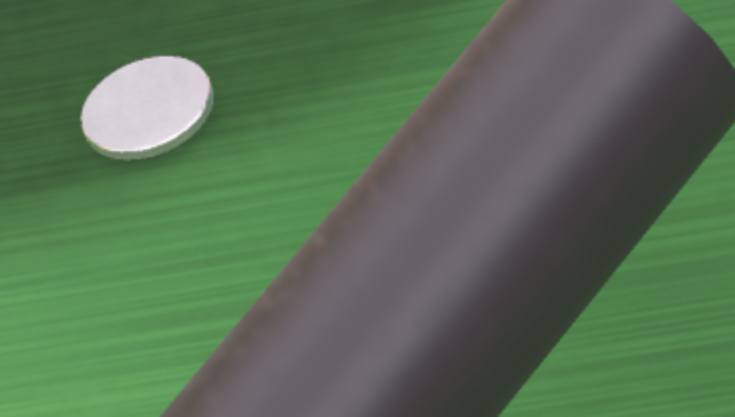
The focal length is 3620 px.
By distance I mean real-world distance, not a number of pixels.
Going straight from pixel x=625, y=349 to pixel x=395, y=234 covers 15.6 cm.
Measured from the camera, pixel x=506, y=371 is 29.6 cm away.
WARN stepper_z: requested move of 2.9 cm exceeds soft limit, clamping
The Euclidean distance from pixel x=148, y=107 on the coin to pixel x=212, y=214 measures 2.4 cm.
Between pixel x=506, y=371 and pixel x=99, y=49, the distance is 22.9 cm.
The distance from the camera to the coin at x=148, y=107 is 50.1 cm.
